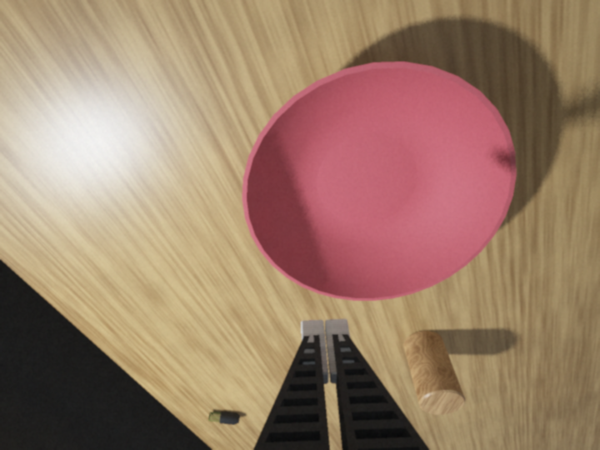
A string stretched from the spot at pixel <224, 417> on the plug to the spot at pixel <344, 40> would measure 18.2 inches.
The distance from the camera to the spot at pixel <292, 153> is 9.1 inches.
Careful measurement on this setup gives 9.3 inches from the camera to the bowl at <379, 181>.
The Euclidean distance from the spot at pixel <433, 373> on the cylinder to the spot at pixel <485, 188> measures 6.8 inches.
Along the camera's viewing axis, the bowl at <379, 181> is 9.3 inches out.
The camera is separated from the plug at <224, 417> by 16.4 inches.
